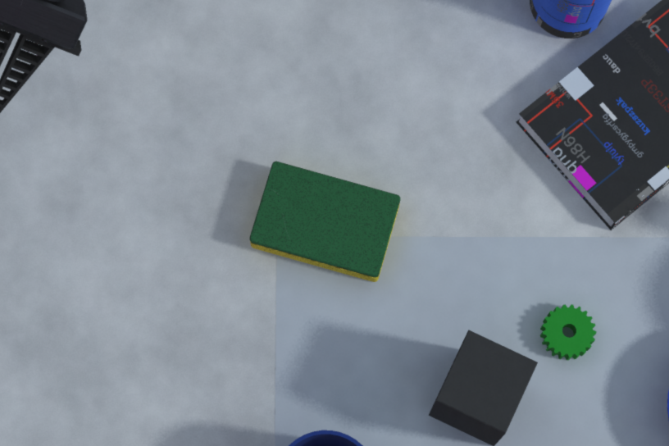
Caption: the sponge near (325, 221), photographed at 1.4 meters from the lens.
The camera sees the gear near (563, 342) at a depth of 1.39 meters.
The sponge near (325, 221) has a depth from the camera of 1.4 meters.
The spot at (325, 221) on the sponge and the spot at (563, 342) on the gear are 0.22 meters apart.
